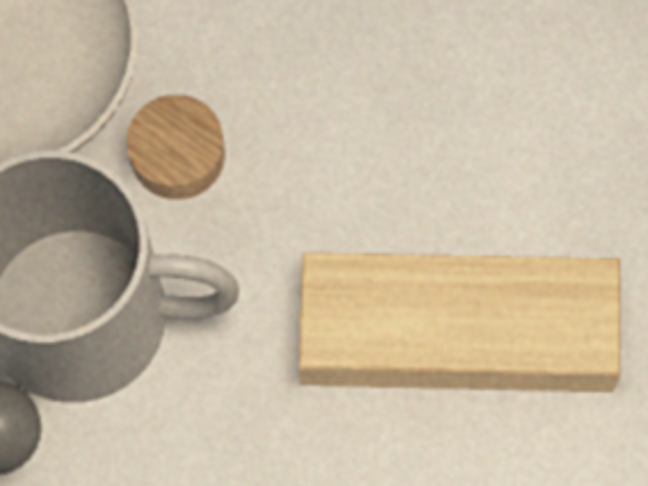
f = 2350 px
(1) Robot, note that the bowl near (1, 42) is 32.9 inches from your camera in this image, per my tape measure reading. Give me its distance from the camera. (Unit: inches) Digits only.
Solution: 32.9
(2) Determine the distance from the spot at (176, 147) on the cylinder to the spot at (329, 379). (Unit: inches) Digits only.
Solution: 3.8
